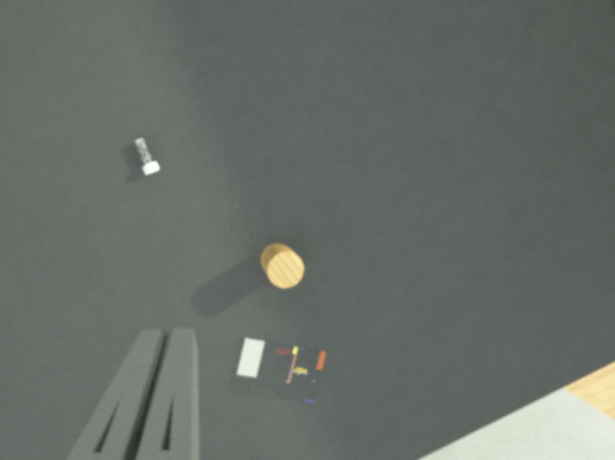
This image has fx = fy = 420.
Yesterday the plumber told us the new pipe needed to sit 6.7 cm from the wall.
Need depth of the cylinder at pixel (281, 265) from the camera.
approximately 35.9 cm
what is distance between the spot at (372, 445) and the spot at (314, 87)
approximately 36.6 cm
